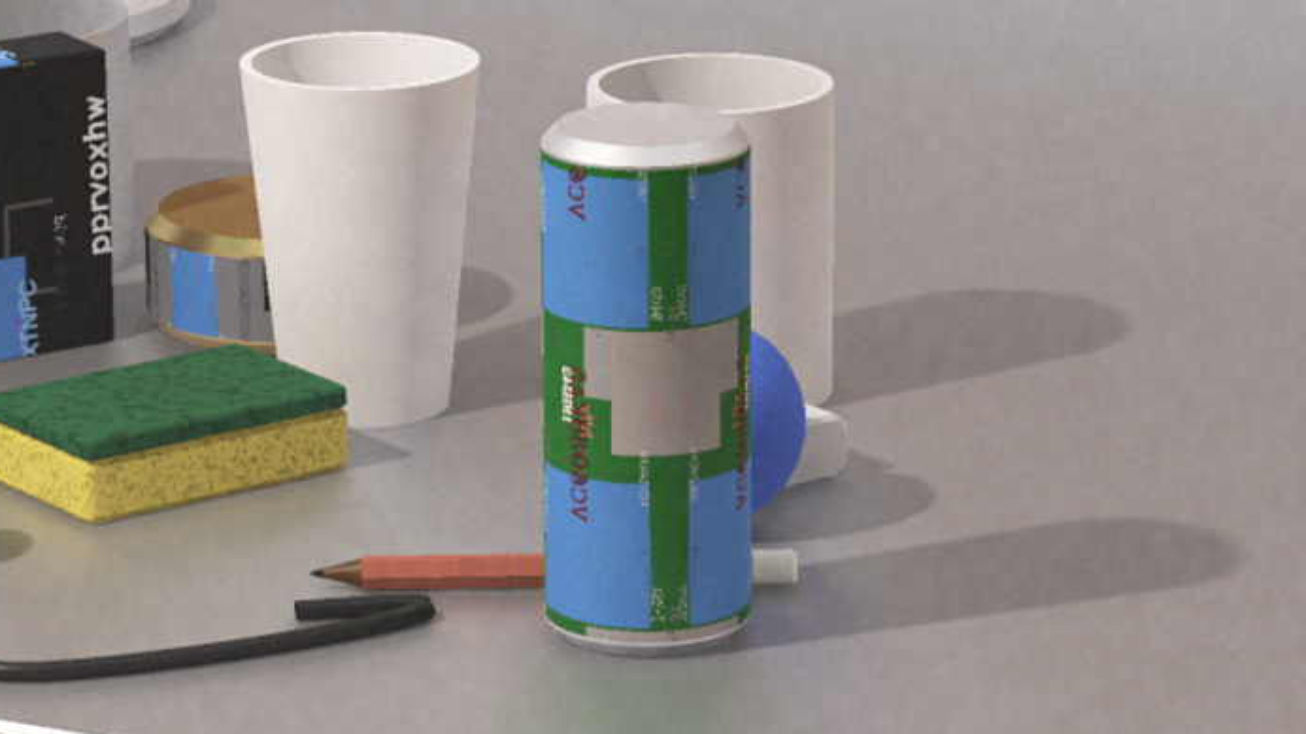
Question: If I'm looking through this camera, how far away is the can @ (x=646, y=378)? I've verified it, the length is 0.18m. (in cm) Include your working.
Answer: Actual size ≈ 18.0 cm (given)
Opposite edges: (645, 102), (645, 655)
Apparent size = 655 − 102 = 553 px
Focal length ≈ 6750 px
Distance = focal length × actual size ÷ apparent size = 6750 × 18.0 ÷ 553 = 219.7 cm
